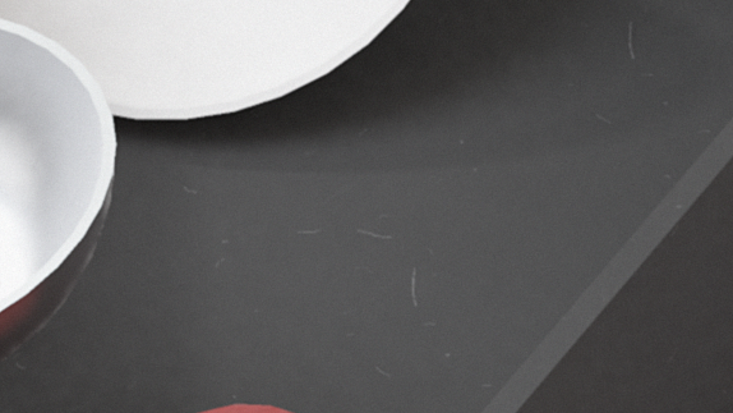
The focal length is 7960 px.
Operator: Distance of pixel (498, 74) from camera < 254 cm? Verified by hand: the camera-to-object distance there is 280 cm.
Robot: No.
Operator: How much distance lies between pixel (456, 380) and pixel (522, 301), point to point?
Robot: 5 cm.
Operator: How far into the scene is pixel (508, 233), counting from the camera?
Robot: 273 cm.
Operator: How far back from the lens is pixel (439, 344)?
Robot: 268 cm.
